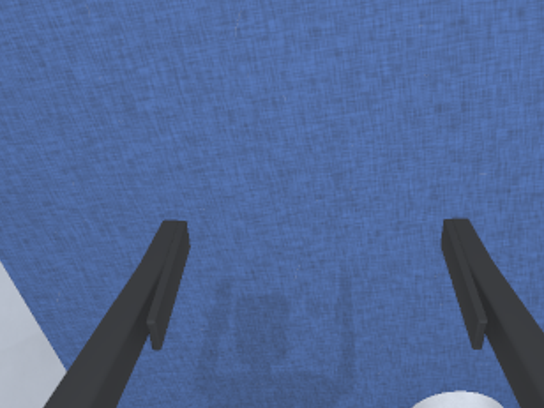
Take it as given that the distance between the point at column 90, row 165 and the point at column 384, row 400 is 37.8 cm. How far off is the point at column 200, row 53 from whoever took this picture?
around 38.2 cm
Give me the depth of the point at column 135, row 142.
around 42.8 cm
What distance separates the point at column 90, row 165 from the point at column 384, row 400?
37.8 cm
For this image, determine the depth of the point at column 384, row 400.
around 59 cm
